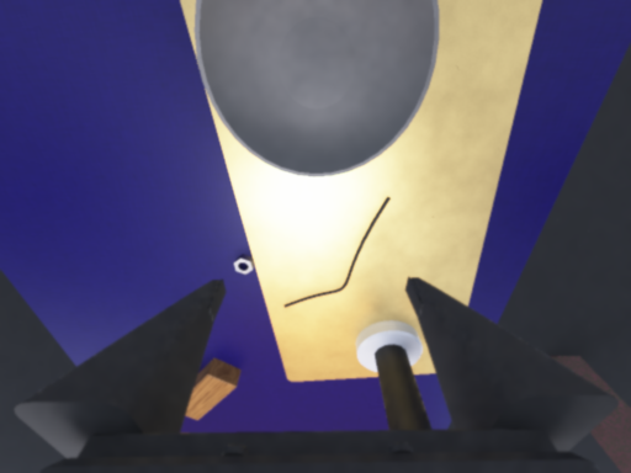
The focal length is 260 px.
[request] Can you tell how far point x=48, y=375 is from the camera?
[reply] about 1.886 metres
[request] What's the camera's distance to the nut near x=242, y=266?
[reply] about 0.307 metres
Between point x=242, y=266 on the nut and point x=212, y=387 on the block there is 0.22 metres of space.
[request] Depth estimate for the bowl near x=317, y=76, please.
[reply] about 0.211 metres
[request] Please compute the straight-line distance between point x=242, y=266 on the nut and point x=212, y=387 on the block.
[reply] 0.22 metres
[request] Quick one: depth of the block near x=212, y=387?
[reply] about 0.392 metres
